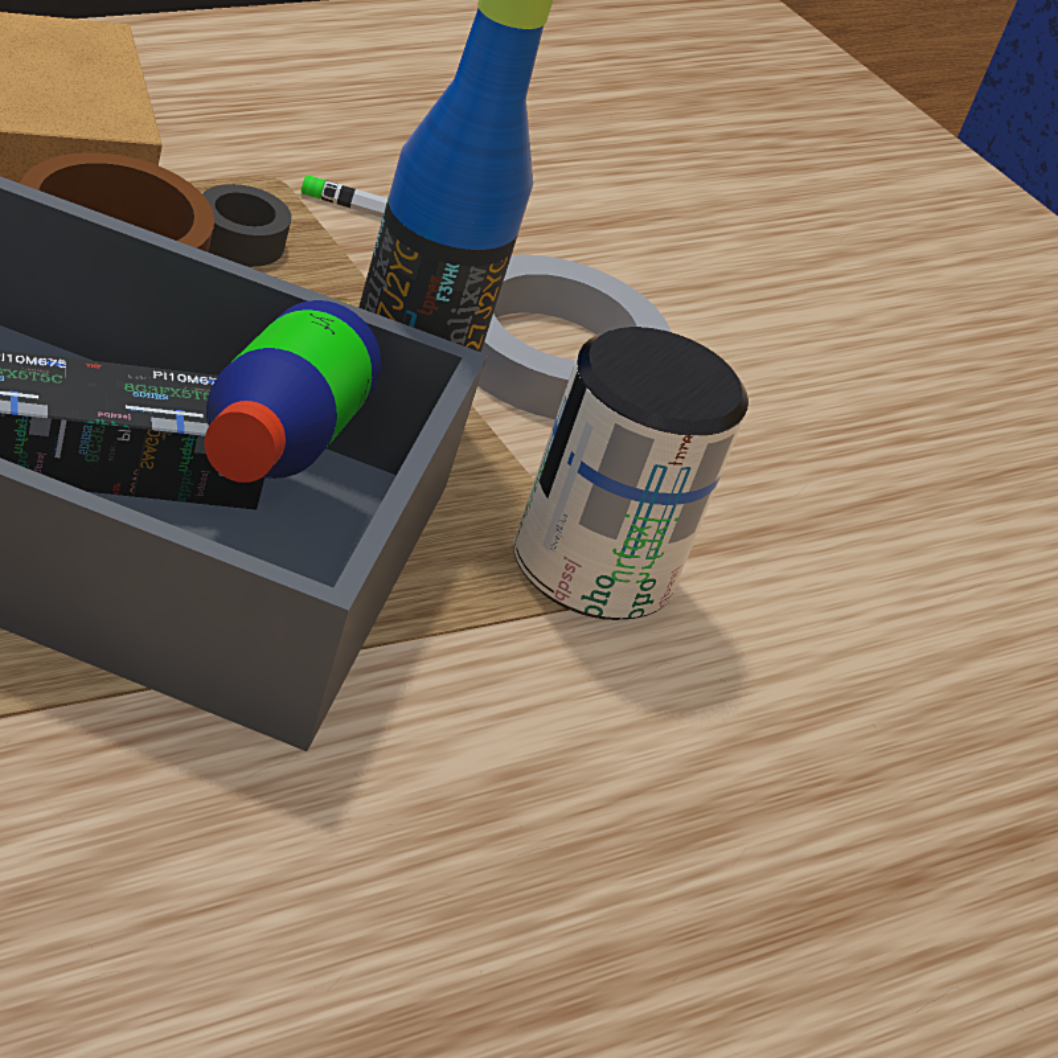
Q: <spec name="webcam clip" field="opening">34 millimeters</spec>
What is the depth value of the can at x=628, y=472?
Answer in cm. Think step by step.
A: Physical size ≈ 12.6 cm
Opposite edges: (580, 612), (679, 334)
Apparent size = √((679 − 580)² + (612 − 334)²) = 295 px
Focal length ≈ 2330 px
Distance = focal length × physical size ÷ apparent size = 2330 × 12.6 ÷ 295 = 99.5 cm
